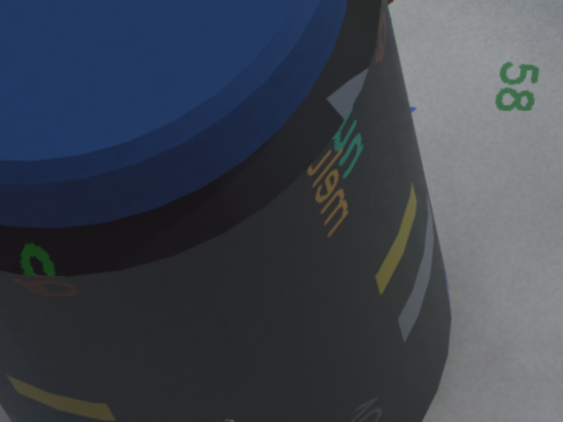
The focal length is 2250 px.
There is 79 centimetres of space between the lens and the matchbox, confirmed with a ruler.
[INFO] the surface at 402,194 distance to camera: 32 centimetres
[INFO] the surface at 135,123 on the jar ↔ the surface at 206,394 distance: 6 centimetres
